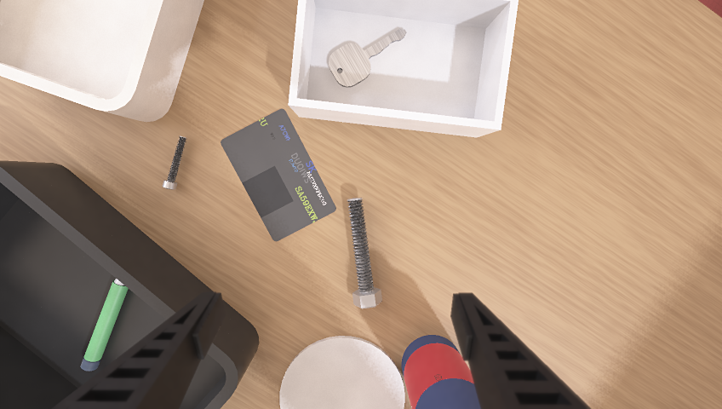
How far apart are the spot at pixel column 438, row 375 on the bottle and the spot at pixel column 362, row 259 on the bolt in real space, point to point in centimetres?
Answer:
9.1 cm
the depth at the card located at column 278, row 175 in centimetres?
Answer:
28.1 cm
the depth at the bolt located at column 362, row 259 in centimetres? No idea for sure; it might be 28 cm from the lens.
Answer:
27.4 cm
